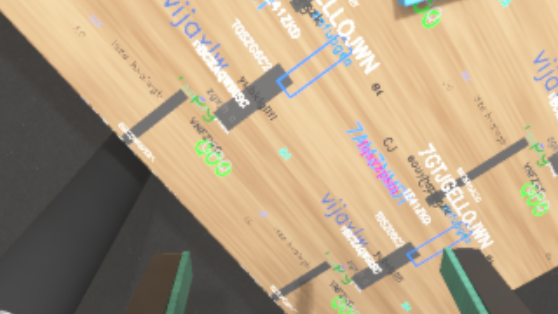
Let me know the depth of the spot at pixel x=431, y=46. around 34.4 cm
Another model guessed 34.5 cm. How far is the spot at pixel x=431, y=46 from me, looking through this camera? around 34.4 cm
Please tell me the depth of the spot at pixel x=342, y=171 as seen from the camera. around 37.7 cm
